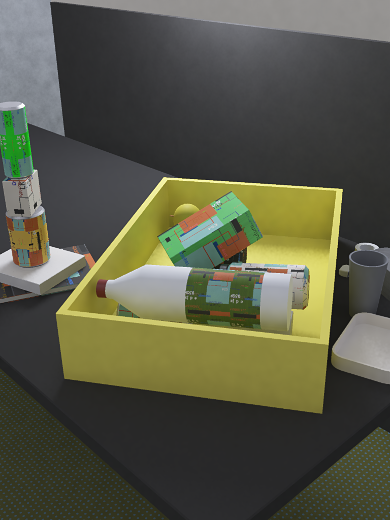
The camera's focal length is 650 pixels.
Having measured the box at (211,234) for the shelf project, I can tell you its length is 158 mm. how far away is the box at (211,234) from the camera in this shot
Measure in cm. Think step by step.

Physical size = 15.8 cm (given)
Endpoints: (171, 260), (250, 212)
Size in the image = sqrt((250 - 171)**2 + (260 - 212)**2) = 92 px
Distance = focal length * physical size / size in the image = 650 * 15.8 / 92 = 111.6 cm
